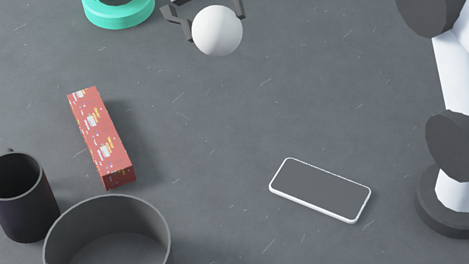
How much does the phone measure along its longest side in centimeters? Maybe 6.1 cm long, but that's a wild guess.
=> 14.6
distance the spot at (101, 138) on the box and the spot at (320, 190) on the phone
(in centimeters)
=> 35.5
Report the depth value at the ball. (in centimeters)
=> 96.5
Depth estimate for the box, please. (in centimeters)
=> 119.4
